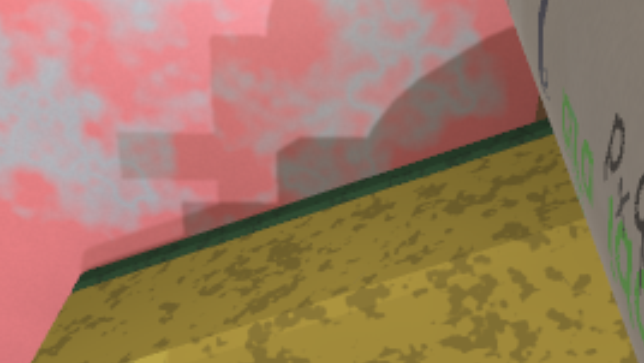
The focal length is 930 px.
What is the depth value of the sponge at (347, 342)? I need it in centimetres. 14.1
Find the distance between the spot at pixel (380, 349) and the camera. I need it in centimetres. 14.1
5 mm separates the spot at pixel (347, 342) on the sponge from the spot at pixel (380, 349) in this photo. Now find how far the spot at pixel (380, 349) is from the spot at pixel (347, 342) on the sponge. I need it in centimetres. 0.5
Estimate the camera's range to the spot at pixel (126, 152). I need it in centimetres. 16.7
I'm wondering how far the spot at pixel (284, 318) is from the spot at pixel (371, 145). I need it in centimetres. 3.9
